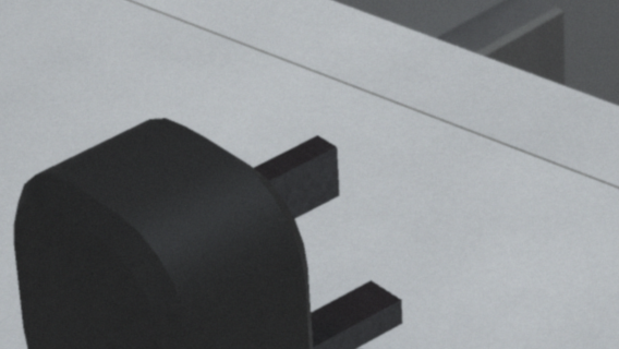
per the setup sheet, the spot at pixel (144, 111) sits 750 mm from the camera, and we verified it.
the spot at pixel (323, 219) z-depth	715 mm
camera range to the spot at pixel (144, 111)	750 mm
